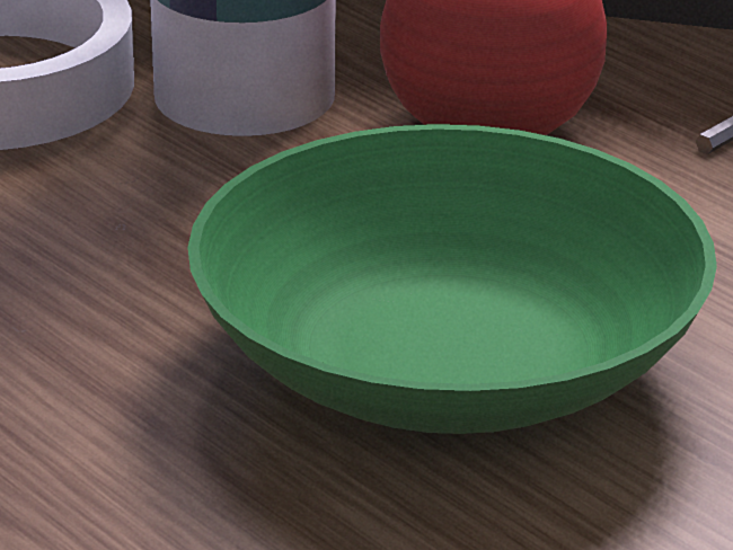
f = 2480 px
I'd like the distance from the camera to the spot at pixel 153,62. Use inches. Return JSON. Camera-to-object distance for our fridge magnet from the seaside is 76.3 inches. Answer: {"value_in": 31.9}
